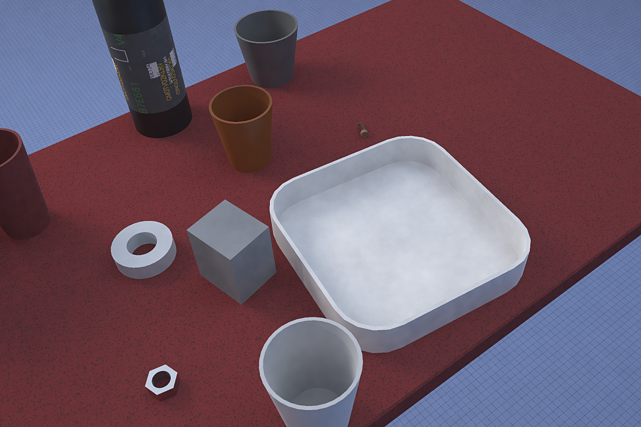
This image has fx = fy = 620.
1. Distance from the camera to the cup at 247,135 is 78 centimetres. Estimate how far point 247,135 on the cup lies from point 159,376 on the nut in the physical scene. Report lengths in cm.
approximately 31 centimetres
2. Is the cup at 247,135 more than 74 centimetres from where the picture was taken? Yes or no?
yes
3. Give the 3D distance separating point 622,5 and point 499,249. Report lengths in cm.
approximately 287 centimetres
